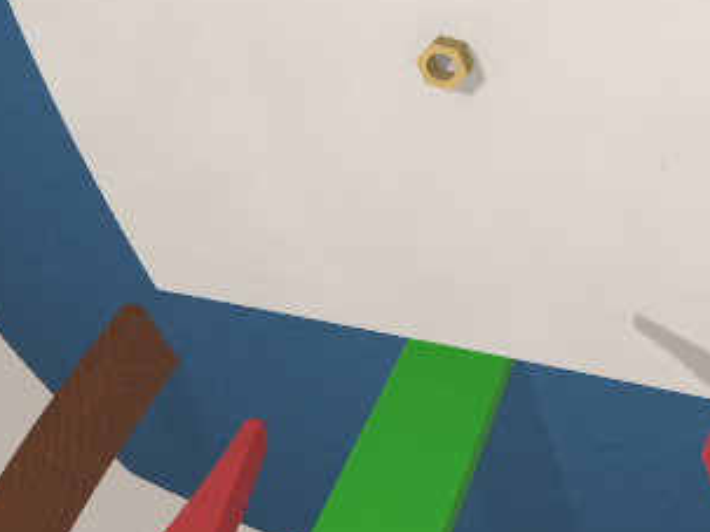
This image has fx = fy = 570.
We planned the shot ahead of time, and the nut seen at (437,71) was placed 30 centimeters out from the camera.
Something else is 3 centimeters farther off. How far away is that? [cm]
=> 33 centimeters
